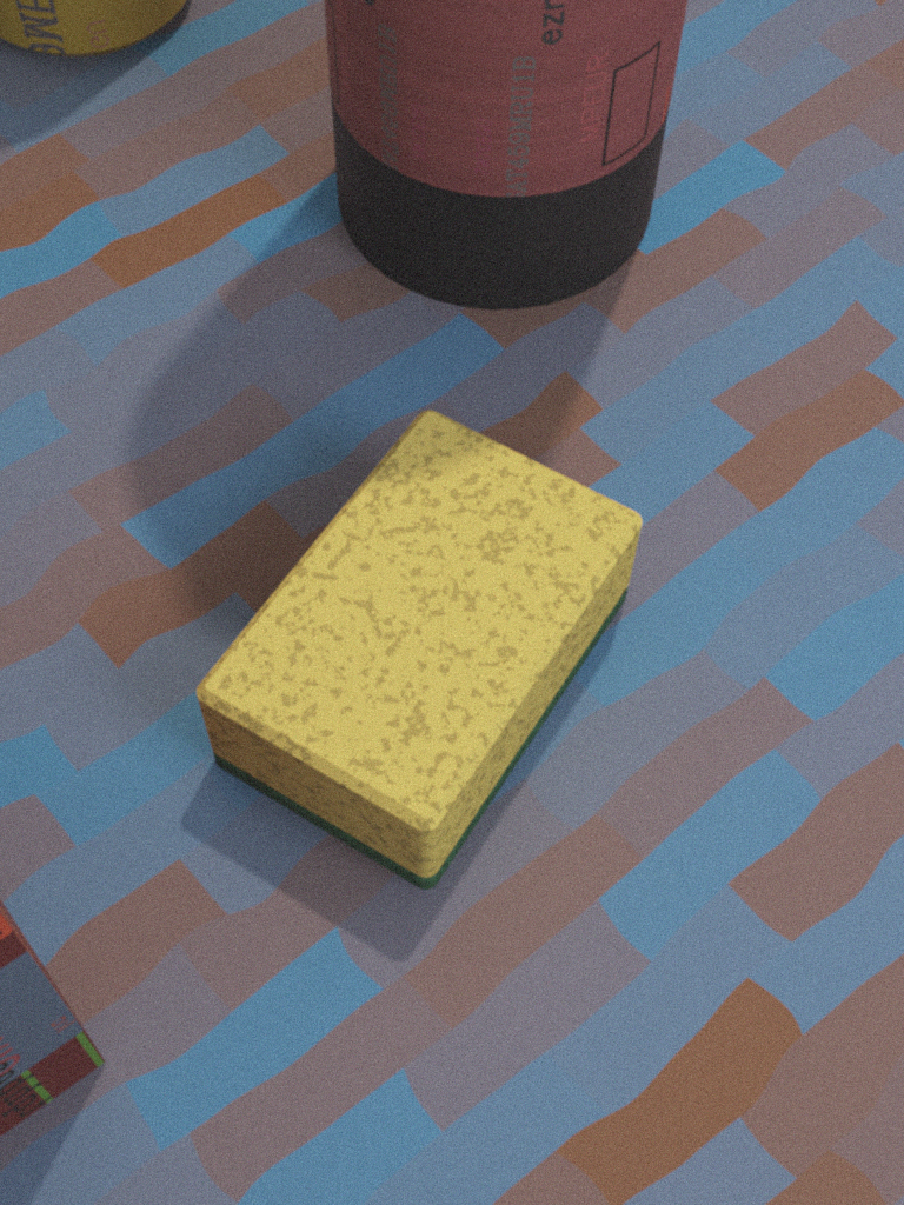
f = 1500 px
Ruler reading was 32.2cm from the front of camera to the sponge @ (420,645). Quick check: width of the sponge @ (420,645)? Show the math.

Depth ≈ 32.2 cm, as given
Edges: (302, 556), (546, 718)
Apparent size = √((546 - 302)² + (718 - 556)²) = 293 px
Real size = depth · apparent size / focal length = 32.2 · 293 / 1500 = 6.3 cm
